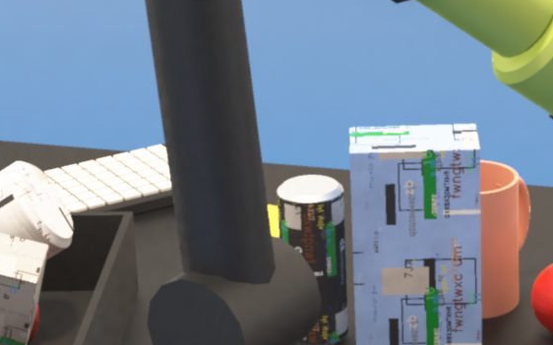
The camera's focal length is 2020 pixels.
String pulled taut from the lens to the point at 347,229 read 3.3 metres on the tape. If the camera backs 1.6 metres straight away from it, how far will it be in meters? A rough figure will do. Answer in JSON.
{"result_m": 4.9}
